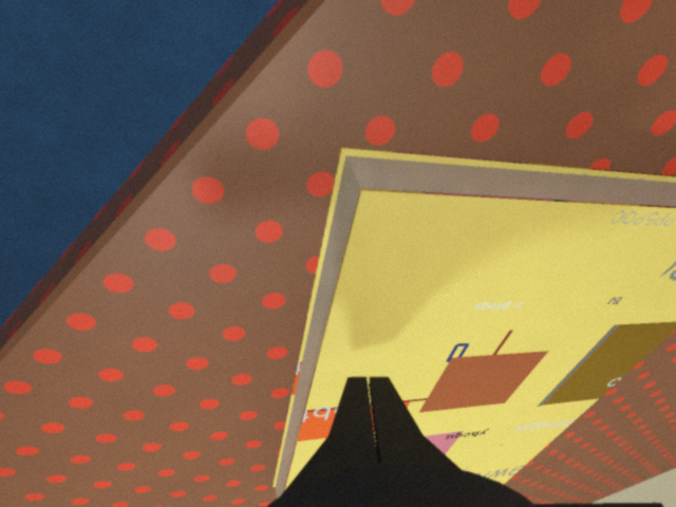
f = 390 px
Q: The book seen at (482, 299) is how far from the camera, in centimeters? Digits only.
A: 12.2
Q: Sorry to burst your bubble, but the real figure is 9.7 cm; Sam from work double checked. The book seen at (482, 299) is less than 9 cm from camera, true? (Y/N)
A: N.
